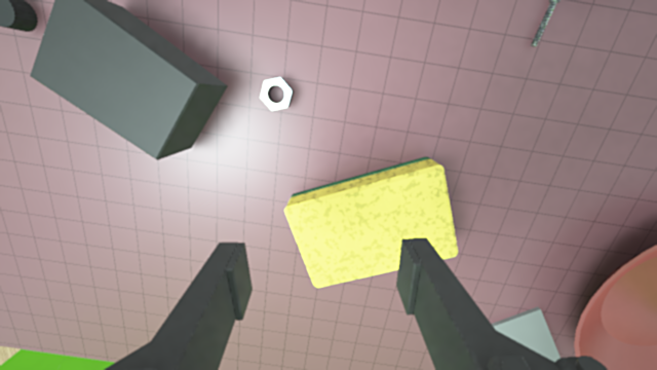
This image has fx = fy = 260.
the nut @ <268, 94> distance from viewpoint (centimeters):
14.9
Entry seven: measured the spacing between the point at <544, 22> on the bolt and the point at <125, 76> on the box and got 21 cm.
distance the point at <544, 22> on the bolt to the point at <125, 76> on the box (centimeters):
21
